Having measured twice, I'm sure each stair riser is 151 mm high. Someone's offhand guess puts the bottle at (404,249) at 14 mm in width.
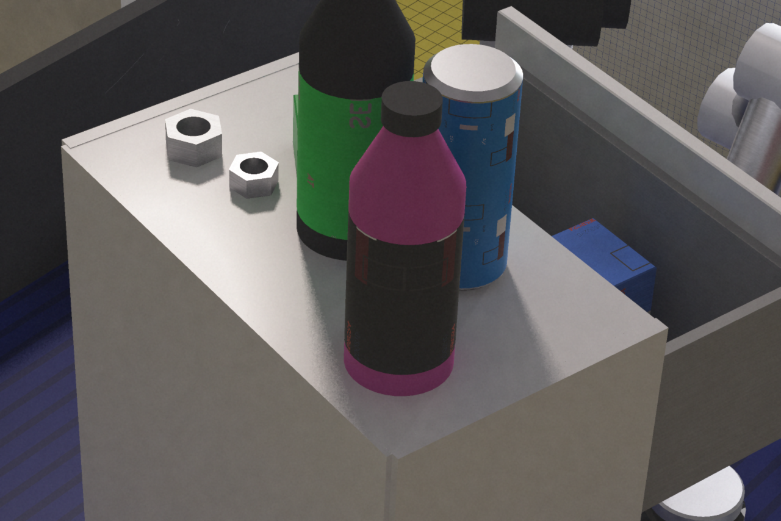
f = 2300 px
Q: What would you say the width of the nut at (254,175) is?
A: The true width of the nut at (254,175) is 28 mm.
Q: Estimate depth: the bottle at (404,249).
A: The camera is separated from the bottle at (404,249) by 1150 mm.
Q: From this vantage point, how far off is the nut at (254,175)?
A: The depth of the nut at (254,175) is 1337 mm.
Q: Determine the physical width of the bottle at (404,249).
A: The bottle at (404,249) has a width of 58 mm.
